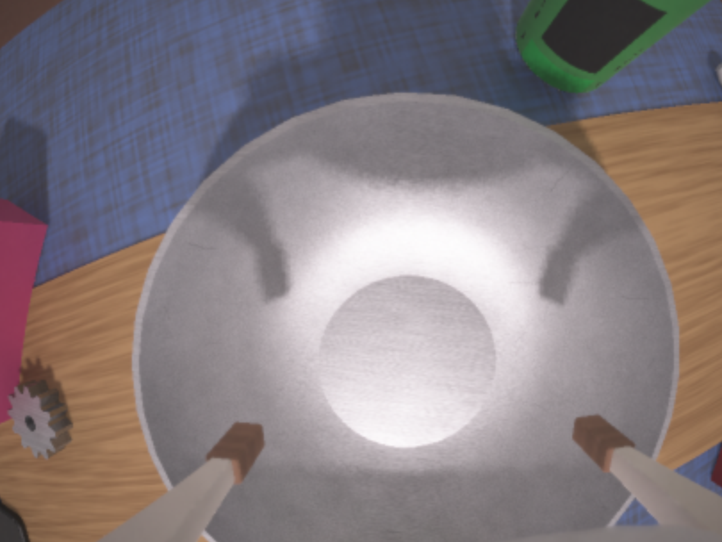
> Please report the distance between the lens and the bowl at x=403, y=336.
That's 172 mm.
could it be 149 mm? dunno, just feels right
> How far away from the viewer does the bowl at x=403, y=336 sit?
Approximately 172 mm.
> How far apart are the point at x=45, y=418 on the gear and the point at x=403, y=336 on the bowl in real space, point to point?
Around 203 mm.
